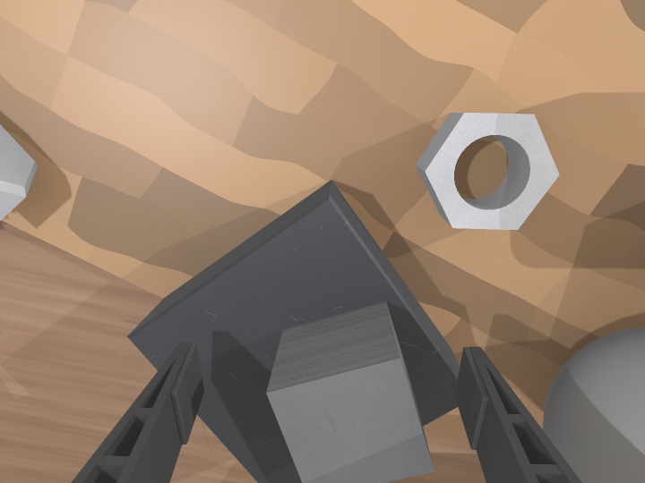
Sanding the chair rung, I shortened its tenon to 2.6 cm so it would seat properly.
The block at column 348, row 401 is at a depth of 9.7 cm.
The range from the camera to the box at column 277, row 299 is 12.4 cm.
